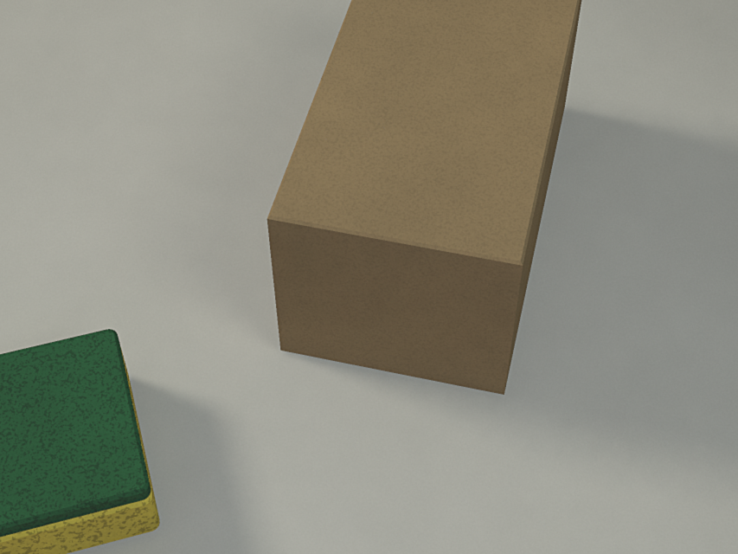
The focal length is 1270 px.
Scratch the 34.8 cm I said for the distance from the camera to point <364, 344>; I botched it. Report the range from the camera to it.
That's 40.6 cm.
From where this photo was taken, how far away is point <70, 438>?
37 cm from the camera.
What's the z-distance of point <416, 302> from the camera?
38.2 cm.
